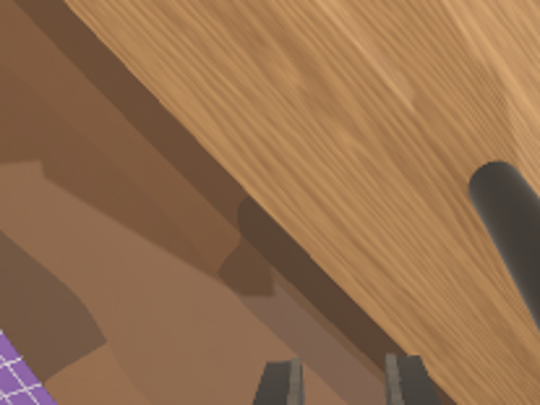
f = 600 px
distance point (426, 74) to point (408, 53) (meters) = 0.041
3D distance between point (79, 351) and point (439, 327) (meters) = 0.918
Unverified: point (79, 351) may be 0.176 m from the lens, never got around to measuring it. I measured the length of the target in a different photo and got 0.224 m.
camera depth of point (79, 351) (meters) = 0.174
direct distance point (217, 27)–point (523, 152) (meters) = 0.496
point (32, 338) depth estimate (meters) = 0.174
